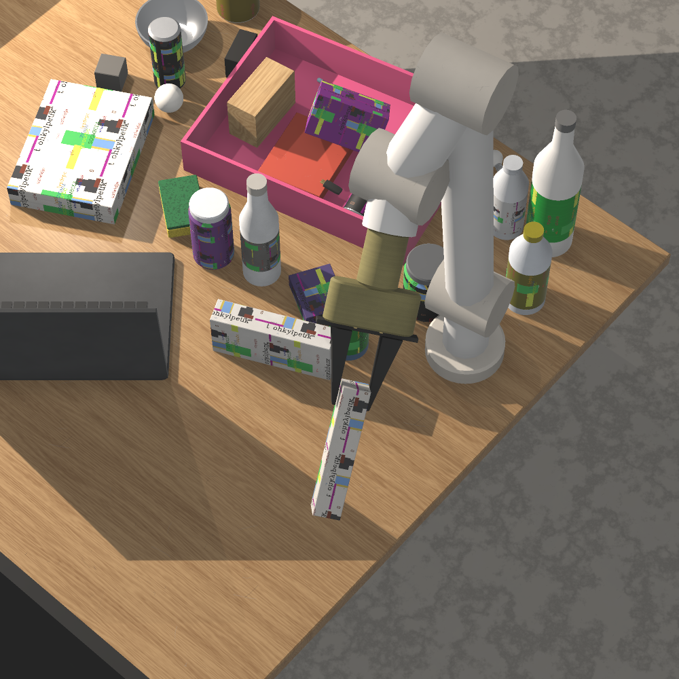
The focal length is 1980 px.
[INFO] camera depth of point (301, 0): 4.6 m
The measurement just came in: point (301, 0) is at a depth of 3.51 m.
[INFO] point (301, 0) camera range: 3.51 m
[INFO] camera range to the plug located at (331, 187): 2.41 m
